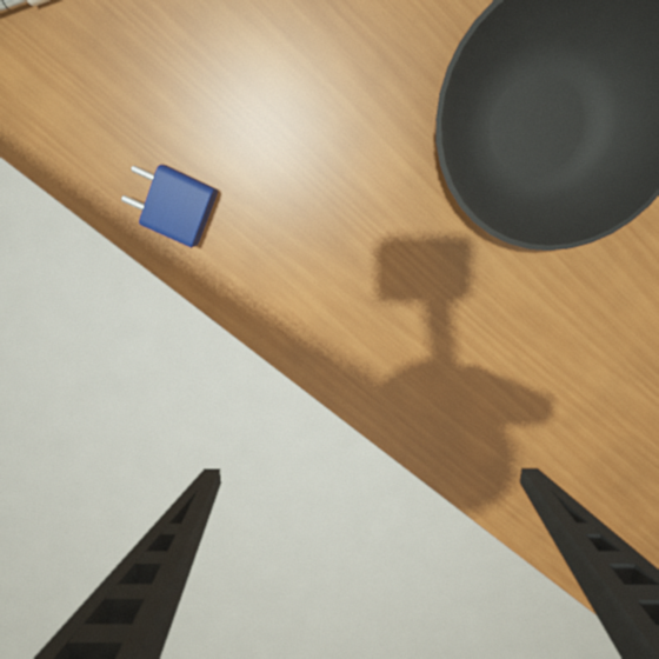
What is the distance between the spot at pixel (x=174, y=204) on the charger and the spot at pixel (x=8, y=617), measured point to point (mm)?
1652 mm
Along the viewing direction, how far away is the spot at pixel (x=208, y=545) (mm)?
1278 mm
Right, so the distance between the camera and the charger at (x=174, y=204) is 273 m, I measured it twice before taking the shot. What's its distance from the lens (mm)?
About 273 mm, going by the photo. Is 273 m a typo?
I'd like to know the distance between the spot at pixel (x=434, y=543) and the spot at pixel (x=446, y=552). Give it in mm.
48 mm
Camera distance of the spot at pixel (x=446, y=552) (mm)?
1293 mm
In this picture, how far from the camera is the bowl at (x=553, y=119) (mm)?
274 mm
